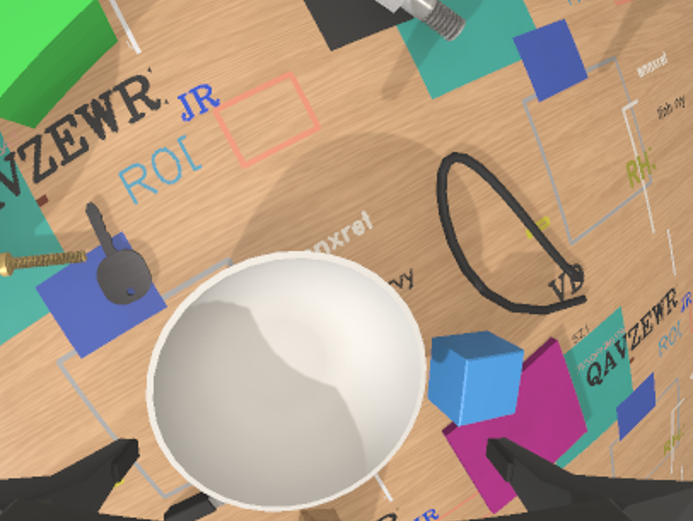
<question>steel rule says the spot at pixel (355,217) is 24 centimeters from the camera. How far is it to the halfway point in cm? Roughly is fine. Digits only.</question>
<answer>12</answer>
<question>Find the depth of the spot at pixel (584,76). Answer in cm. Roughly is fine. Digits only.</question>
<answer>28</answer>
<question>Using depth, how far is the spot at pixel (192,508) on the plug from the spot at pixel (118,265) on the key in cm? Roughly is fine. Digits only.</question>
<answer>14</answer>
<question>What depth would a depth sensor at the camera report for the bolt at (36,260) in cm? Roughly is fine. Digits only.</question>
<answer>18</answer>
